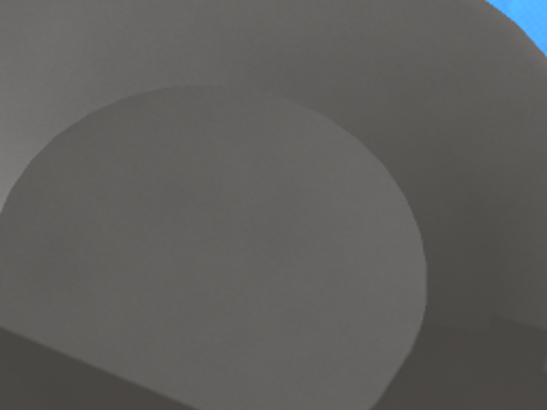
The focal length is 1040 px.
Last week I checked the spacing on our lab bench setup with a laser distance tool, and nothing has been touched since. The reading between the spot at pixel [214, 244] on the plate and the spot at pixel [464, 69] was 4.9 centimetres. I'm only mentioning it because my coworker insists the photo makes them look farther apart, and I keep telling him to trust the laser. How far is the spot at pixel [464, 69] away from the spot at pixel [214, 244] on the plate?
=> I get 4.9 centimetres.
